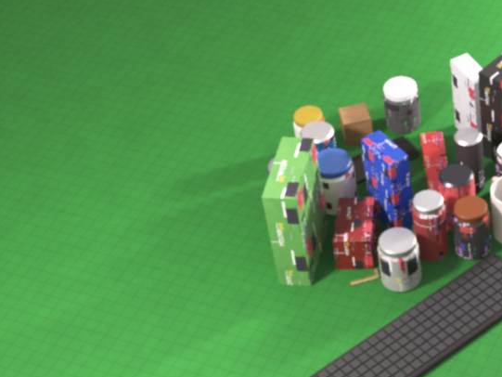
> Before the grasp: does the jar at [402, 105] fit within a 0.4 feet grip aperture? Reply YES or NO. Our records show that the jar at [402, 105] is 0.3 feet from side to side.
YES
